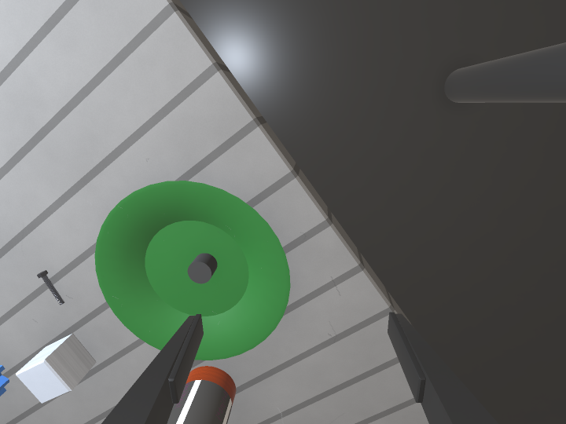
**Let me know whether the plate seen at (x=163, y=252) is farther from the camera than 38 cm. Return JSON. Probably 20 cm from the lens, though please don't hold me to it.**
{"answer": false}

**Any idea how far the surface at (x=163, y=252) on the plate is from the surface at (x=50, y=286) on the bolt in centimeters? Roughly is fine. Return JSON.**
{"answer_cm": 10}

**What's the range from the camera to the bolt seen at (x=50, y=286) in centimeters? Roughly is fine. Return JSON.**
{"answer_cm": 27}

